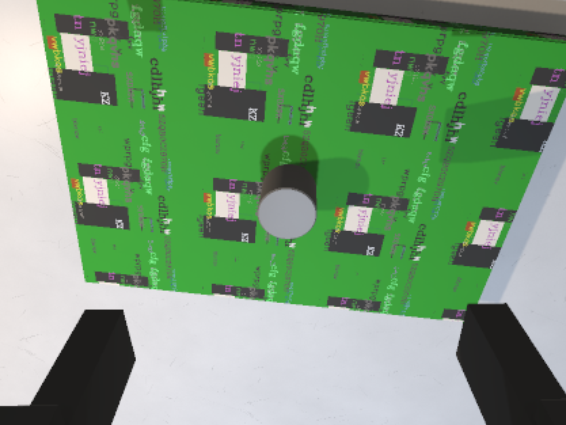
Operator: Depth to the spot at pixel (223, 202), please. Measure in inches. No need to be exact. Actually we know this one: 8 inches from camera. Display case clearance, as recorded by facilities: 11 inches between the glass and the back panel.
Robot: 8
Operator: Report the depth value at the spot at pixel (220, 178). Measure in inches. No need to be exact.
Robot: 8
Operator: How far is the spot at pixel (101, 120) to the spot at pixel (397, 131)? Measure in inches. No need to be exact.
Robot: 5
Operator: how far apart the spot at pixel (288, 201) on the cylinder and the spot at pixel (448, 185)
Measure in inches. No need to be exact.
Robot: 3
